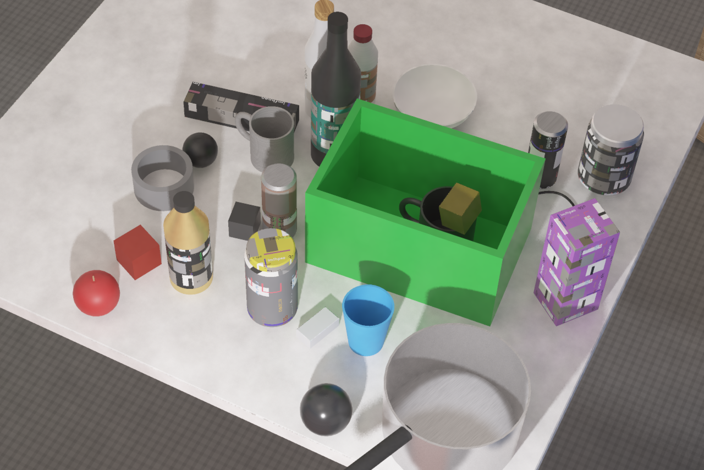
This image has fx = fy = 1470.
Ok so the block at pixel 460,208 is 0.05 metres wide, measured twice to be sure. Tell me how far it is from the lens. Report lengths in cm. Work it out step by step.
Physical size ~ 5.0 cm (from the question)
Edge pixels: (445, 197), (475, 218)
Size in the image = sqrt((475 - 445)**2 + (218 - 197)**2) = 37 px
Depth = focal length * physical size / size in the image = 1470 * 5.0 / 37 = 198.6 cm
